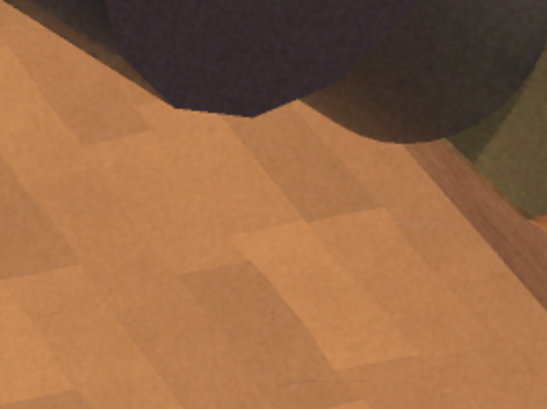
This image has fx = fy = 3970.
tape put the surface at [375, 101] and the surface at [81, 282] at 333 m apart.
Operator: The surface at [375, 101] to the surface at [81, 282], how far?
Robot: 333 m can't be right. It looks like about 333 millimetres.
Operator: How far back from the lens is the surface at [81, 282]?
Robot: 1135 millimetres
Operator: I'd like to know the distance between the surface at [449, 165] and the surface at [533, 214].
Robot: 339 millimetres
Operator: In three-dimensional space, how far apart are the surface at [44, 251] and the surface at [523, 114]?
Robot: 333 millimetres
